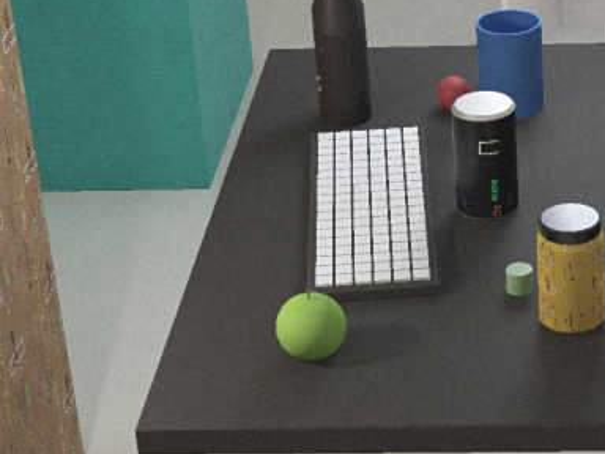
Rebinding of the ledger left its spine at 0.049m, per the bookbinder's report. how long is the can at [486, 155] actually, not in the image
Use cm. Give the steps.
Depth ≈ 203.5 cm
Endpoints: (482, 91), (488, 219)
Size in the image = √((488 - 482)² + (219 - 91)²) = 128 px
Focal length ≈ 1970 px
True size = depth × size in the image / focal length = 203.5 × 128 / 1970 = 13.2 cm
